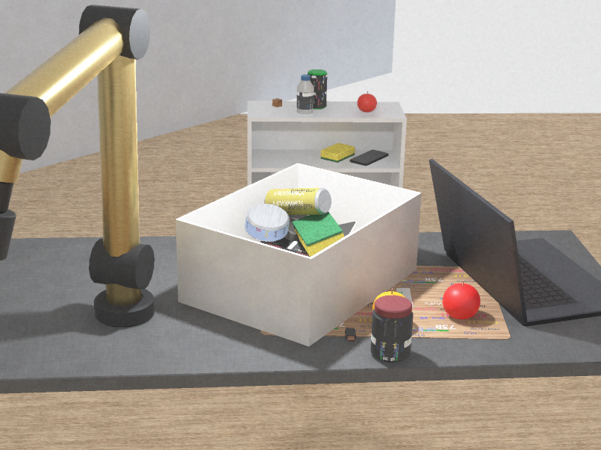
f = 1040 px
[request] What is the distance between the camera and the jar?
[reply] 1.77 meters
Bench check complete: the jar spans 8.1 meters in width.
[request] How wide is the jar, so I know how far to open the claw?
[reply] About 0.07 meters, going by the photo. Is 8.1 meters a typo?
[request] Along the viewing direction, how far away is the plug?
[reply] 1.87 meters
